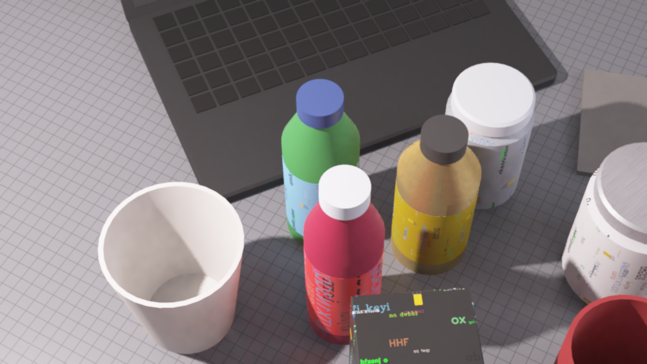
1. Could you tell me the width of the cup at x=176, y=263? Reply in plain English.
roughly 3.5 inches
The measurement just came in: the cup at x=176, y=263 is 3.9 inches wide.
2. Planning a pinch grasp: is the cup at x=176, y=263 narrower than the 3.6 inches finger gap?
nope
